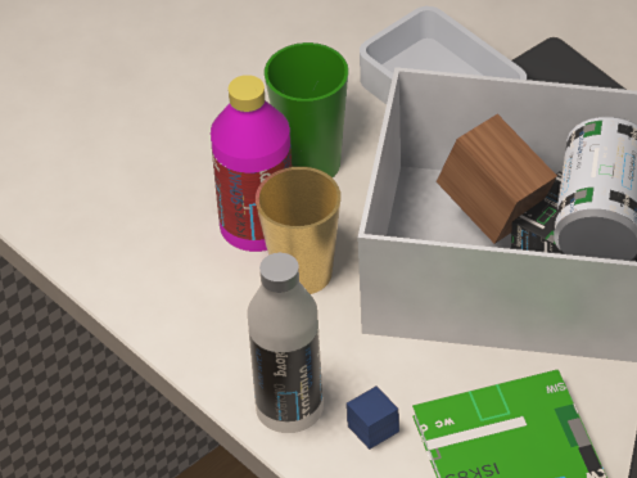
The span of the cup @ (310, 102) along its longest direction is 11 cm.
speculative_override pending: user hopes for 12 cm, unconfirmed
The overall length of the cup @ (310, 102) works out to 11 cm.
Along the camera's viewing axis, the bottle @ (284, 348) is 201 cm out.
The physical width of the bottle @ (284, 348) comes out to 5 cm.
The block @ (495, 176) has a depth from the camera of 213 cm.
